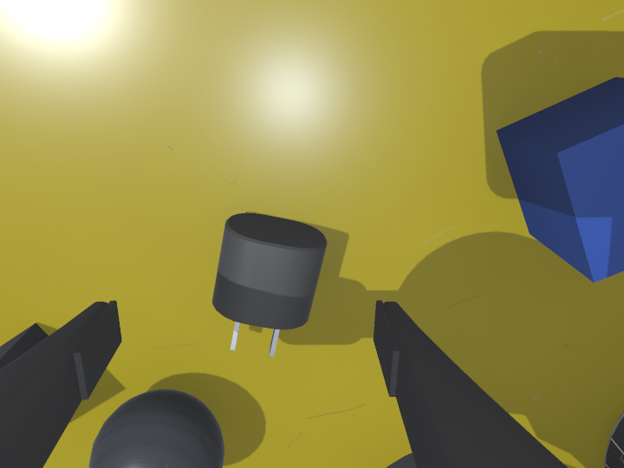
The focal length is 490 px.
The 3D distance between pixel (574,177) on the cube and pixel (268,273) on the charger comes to 8.2 centimeters.
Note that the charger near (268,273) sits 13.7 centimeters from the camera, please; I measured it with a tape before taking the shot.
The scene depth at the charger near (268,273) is 13.7 centimeters.
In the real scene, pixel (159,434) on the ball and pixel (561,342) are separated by 14.1 centimeters, point to point.
